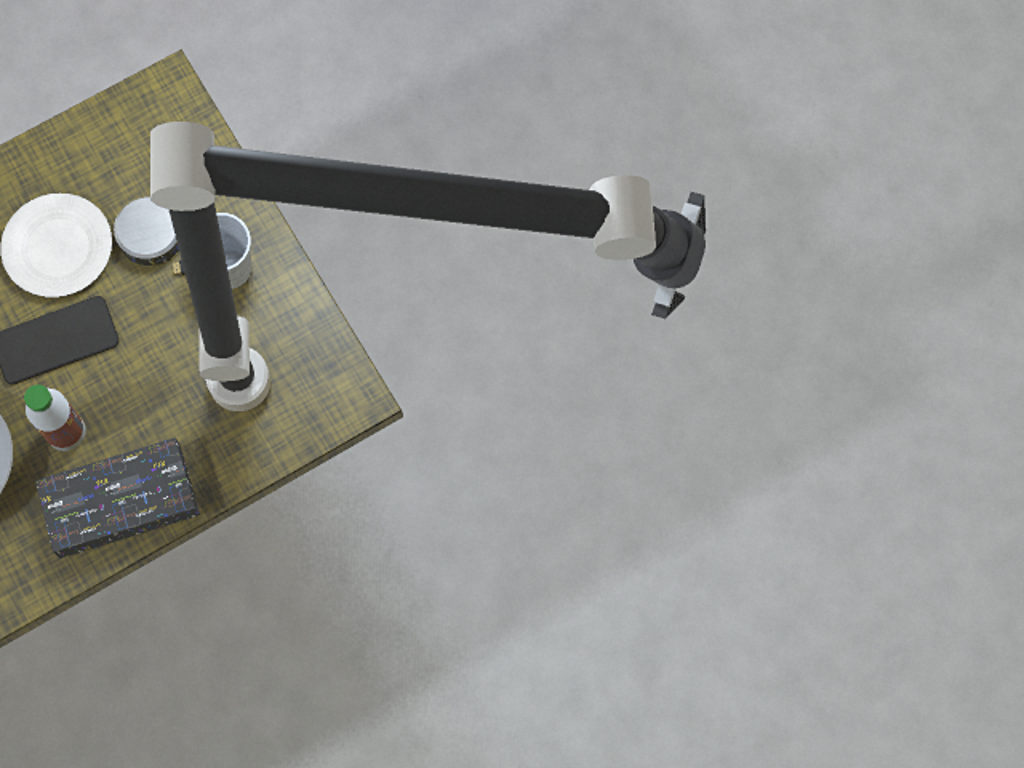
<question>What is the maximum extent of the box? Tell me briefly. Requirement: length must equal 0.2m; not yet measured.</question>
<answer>Looks like 0.18m.</answer>
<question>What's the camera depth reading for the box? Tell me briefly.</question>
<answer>About 2.3m.</answer>
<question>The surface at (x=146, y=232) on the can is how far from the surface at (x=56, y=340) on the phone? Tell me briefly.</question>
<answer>Somewhere around 0.17m.</answer>
